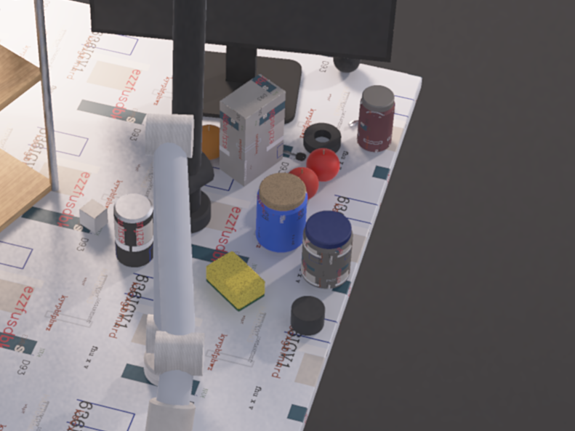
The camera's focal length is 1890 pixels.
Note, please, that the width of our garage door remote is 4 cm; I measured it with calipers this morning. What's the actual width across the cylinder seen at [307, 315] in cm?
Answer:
The span of the cylinder seen at [307, 315] from edge to edge is 5 cm.
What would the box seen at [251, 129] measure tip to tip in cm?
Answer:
The span of the box seen at [251, 129] along its longest direction is 19 cm.
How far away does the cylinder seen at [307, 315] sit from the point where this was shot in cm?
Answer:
Seen from the camera, the cylinder seen at [307, 315] lies at a depth of 310 cm.
